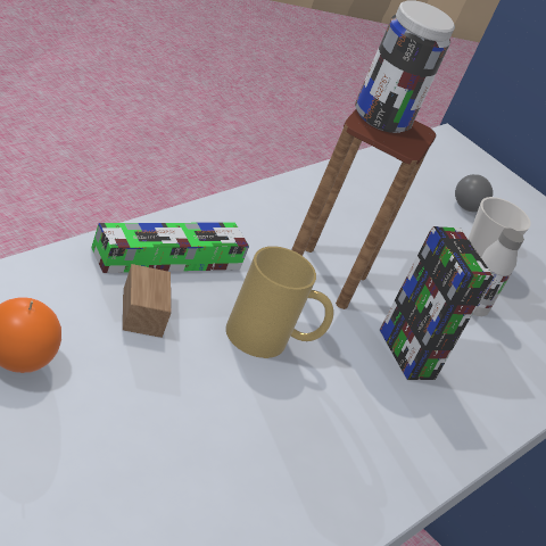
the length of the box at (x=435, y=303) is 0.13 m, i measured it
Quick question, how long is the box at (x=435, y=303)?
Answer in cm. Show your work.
Actual size = 13.0 cm (your figure)
No estimate is needed, so the answer is 13.0 cm.
